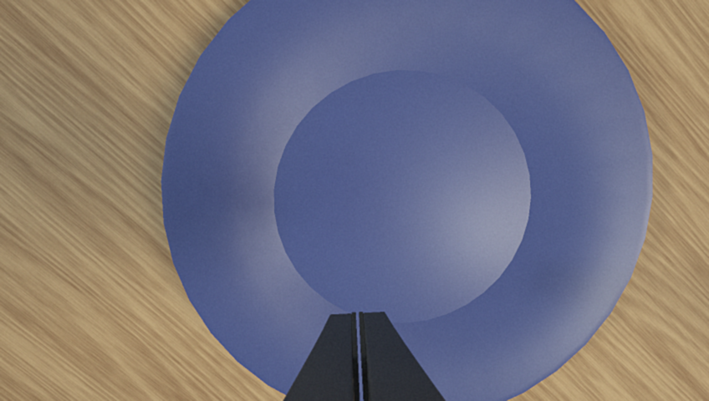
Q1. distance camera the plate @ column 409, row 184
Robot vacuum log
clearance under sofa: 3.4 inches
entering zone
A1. 7 inches or so.

